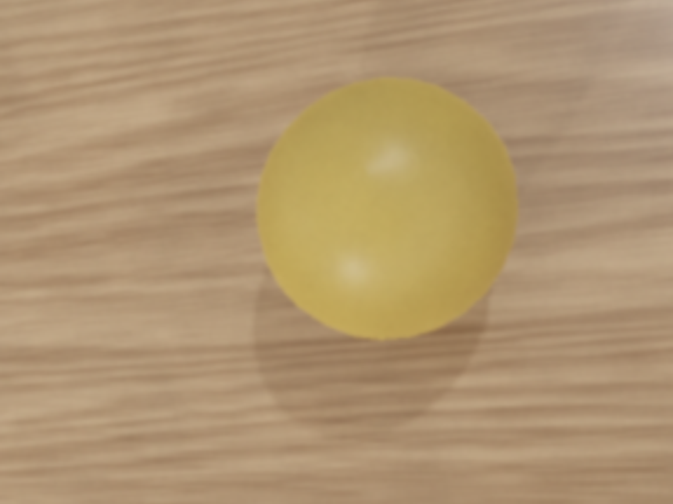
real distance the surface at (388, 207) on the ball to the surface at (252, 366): 4 in
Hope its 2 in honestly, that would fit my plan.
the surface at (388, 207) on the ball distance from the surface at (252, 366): 4 in
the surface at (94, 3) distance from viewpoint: 13 in
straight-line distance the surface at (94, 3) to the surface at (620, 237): 8 in
